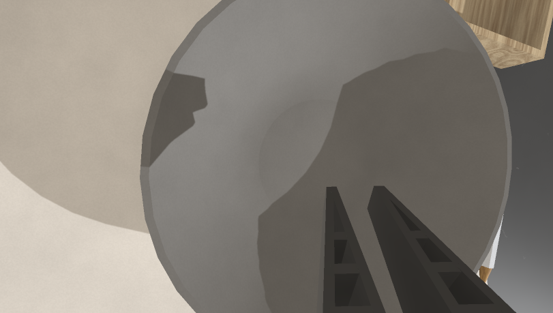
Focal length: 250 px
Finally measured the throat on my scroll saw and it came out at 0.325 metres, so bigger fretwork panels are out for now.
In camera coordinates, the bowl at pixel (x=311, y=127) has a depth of 0.146 metres.
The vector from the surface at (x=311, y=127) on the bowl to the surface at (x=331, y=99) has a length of 0.02 metres.
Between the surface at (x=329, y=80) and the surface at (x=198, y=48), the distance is 0.079 metres.
